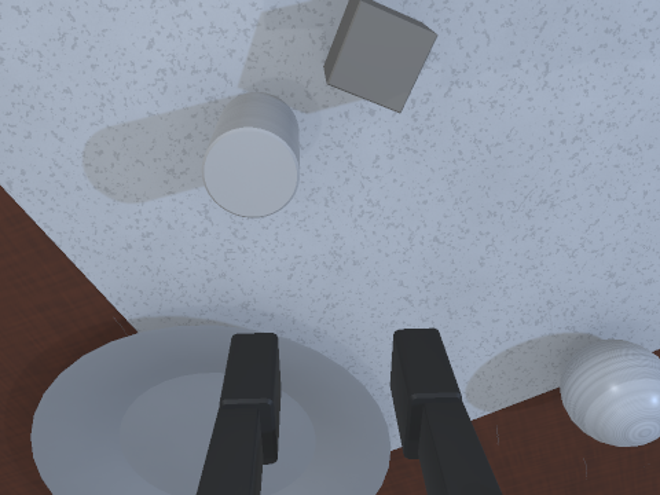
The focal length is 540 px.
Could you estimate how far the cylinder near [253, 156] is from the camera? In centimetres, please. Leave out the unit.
19.4
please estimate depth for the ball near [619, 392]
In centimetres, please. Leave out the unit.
27.2
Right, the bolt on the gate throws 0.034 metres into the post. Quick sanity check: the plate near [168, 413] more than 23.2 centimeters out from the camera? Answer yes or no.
yes
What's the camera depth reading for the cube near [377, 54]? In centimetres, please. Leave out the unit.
19.6
